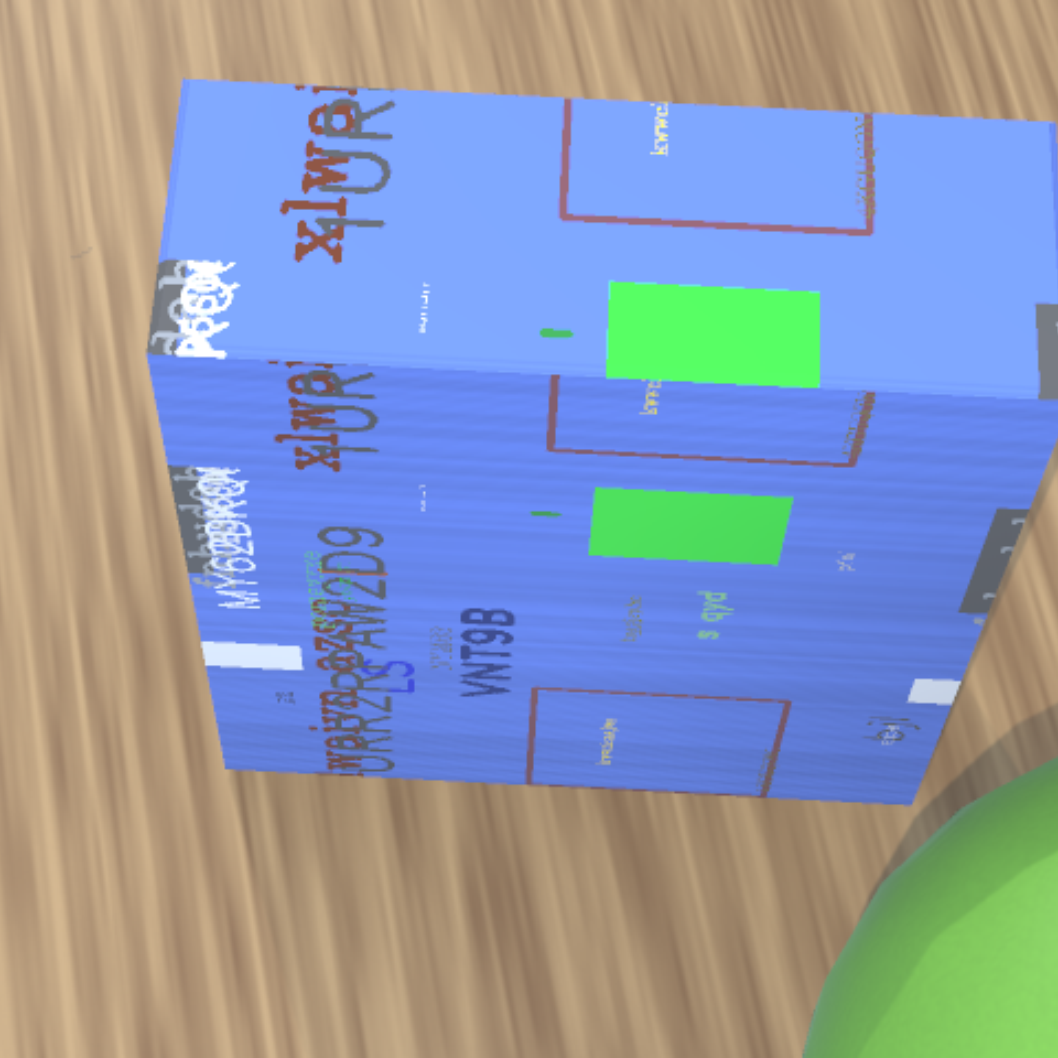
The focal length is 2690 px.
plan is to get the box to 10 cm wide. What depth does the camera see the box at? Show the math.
Real span ≈ 7.6 cm
Endpoints: (160, 422), (1045, 466)
Apparent span = √((1045 − 160)² + (466 − 422)²) = 886 px
Distance = focal length × real span ÷ apparent span = 2690 × 7.6 ÷ 886 = 23.1 cm
